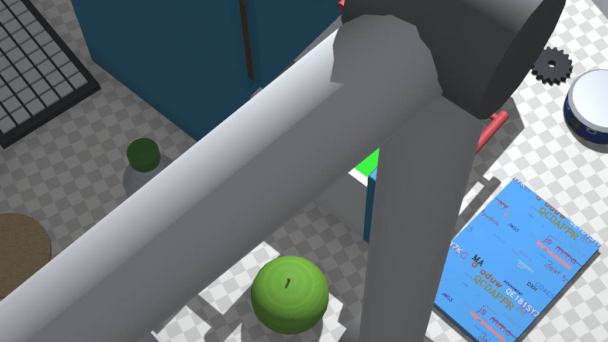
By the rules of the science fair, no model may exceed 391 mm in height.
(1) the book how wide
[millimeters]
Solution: 119 mm
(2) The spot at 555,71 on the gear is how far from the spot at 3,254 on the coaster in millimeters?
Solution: 657 mm
